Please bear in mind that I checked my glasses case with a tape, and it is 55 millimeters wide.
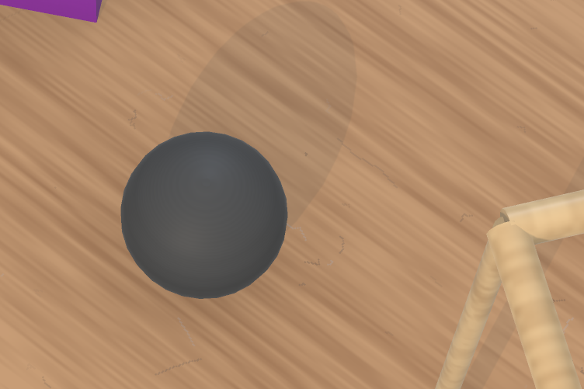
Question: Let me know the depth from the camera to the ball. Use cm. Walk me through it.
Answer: Real size ~ 3.9 cm
Opposite edges: (145, 273), (262, 156)
Size in the image = sqrt((262 - 145)**2 + (273 - 156)**2) = 165 px
Focal length ~ 2530 px
Distance = focal length * real size / size in the image = 2530 * 3.9 / 165 = 59.8 cm
